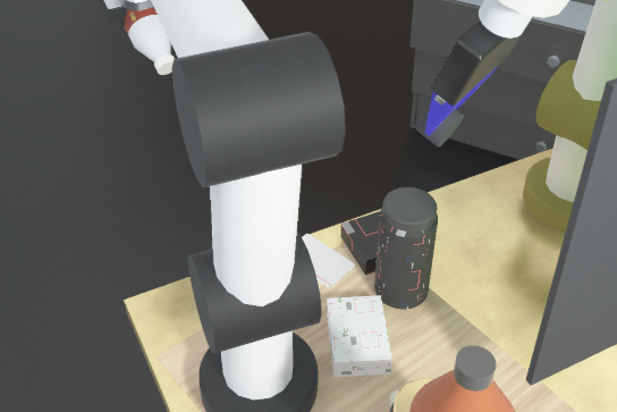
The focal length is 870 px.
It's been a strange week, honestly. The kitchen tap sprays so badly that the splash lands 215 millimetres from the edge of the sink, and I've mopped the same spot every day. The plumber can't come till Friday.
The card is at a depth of 1145 millimetres.
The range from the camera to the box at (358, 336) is 1016 millimetres.
